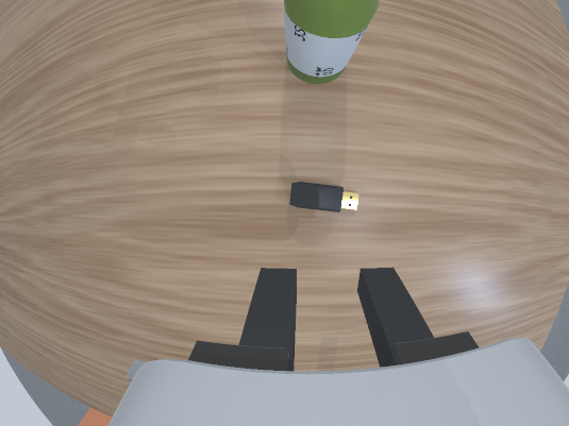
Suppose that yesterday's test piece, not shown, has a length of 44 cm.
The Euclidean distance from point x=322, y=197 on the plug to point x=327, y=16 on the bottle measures 11 cm.
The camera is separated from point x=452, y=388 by 2 cm.
